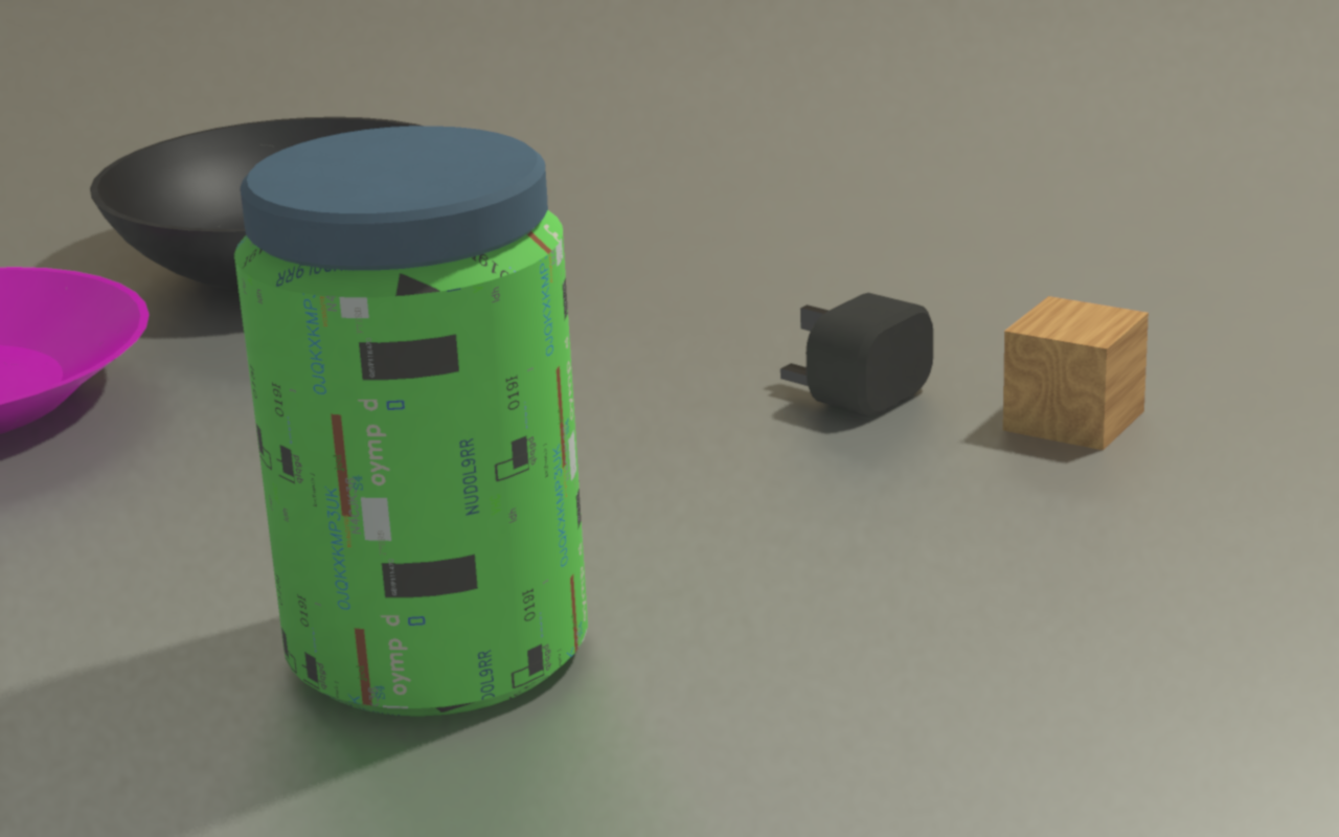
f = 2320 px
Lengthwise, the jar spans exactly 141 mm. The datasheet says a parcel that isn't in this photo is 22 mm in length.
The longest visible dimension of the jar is 141 mm.
